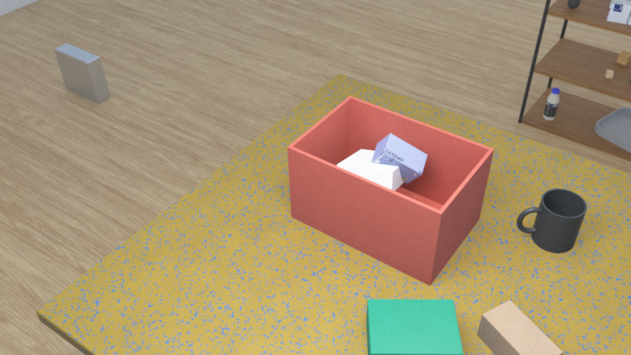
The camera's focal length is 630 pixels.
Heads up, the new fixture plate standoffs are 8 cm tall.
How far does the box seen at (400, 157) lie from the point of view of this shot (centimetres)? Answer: 110.7
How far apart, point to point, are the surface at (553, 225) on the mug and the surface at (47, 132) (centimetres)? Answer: 213.7
